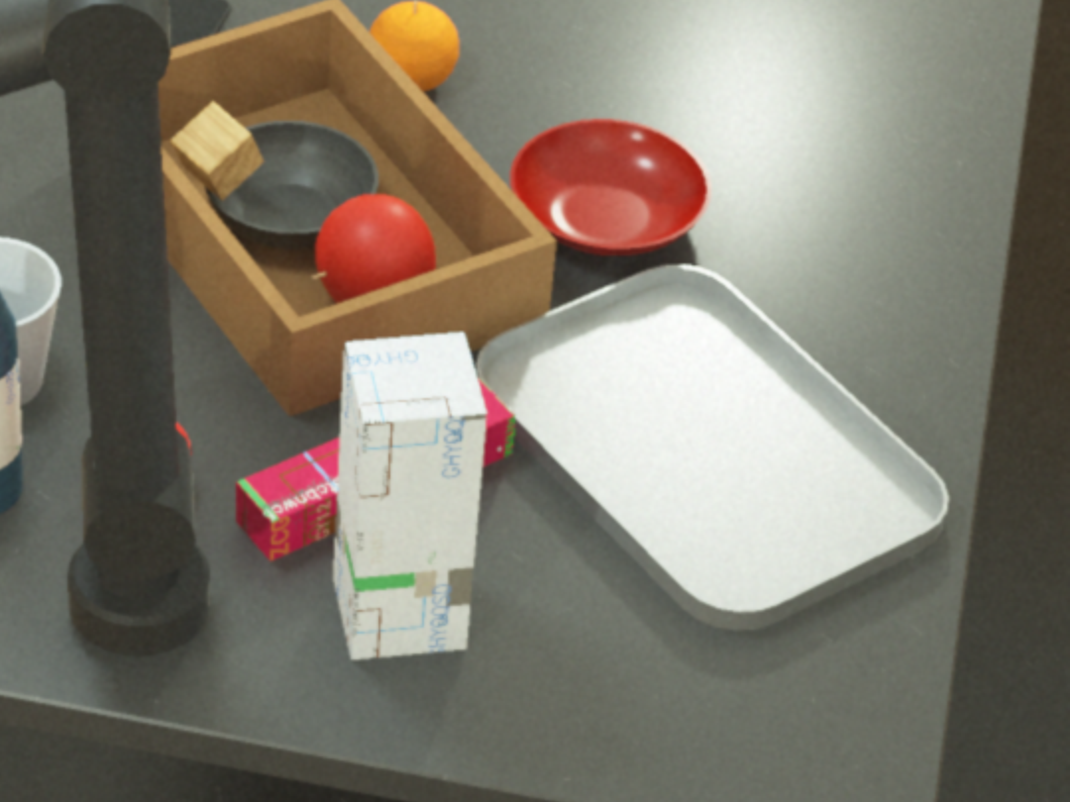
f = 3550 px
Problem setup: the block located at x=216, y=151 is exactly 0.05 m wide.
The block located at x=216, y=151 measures 0.05 m across.
